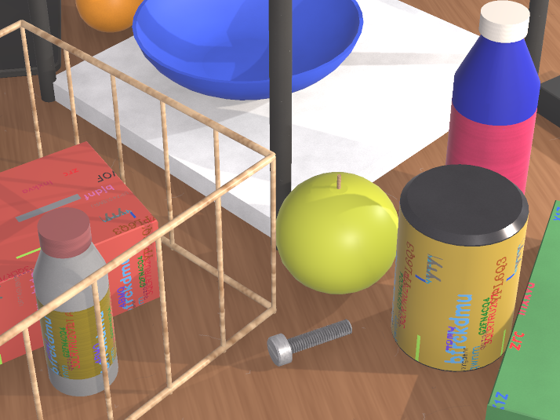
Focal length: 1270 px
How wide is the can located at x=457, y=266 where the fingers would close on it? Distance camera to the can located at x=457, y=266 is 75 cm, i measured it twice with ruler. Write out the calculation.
Depth ≈ 75.0 cm (given)
Edge pixels: (395, 263), (519, 272)
Size in the image = √((519 − 395)² + (272 − 263)²) = 124 px
Actual size = depth × size in the image ÷ focal length = 75.0 × 124 ÷ 1270 = 7.3 cm
